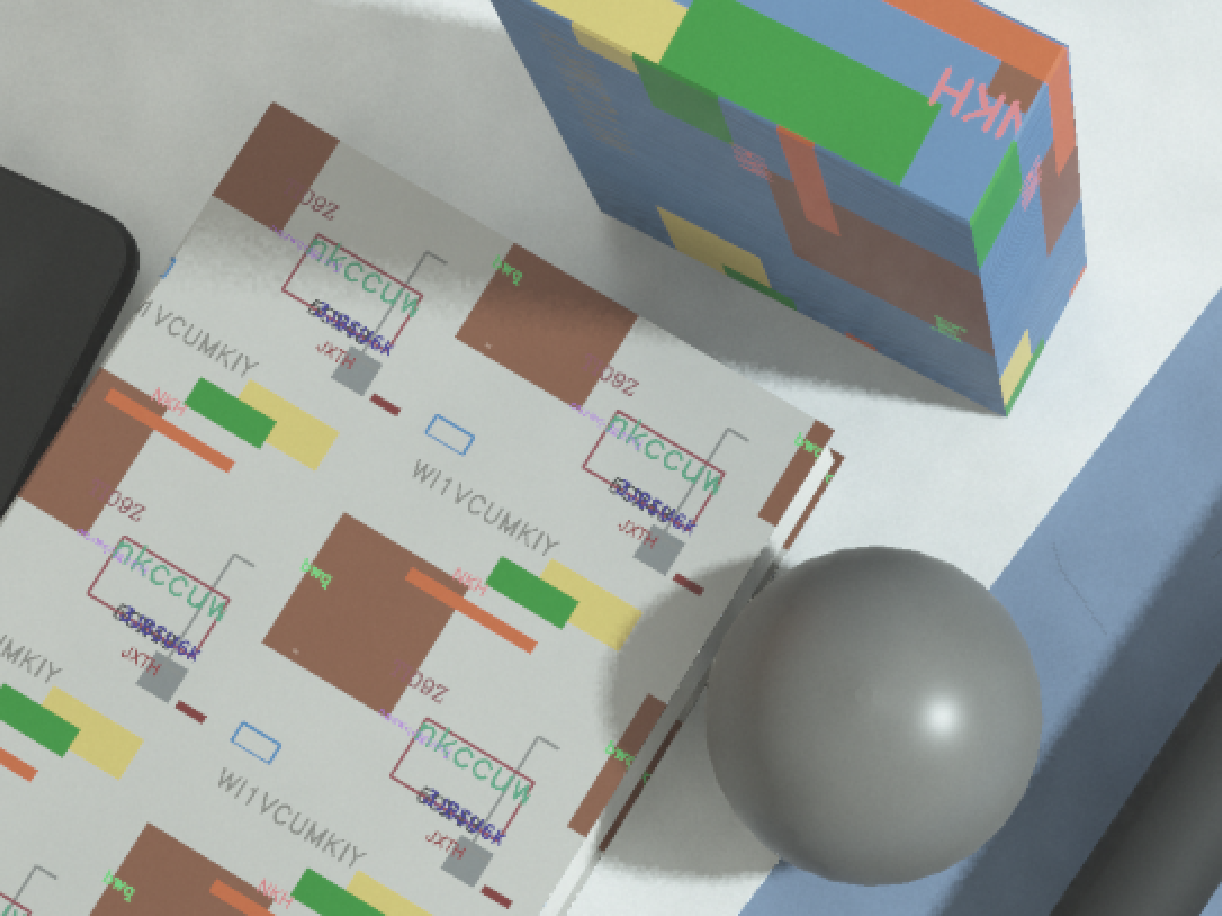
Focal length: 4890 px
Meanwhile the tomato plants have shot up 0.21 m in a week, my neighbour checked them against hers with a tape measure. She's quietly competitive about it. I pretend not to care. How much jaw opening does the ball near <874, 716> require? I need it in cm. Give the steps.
Depth ≈ 95.1 cm
Edges: (754, 835), (993, 596)
Span in the image = sqrt((993 - 754)^2 + (835 - 596)^2) = 338 px
Actual span = depth * span in the image / focal length = 95.1 * 338 / 4890 = 6.6 cm
